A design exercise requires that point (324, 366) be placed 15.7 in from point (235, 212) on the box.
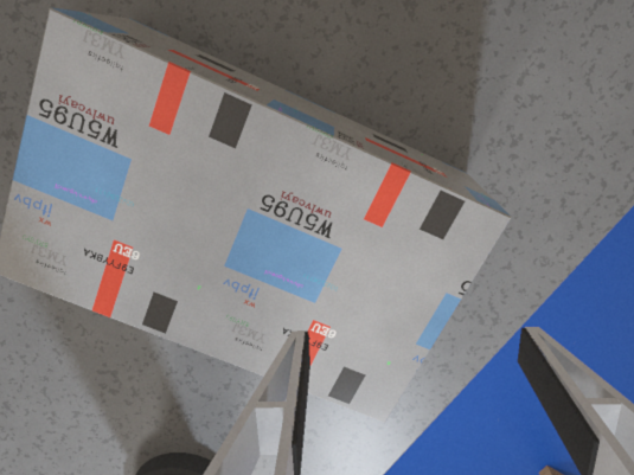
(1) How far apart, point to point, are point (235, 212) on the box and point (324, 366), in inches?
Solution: 3.9 in
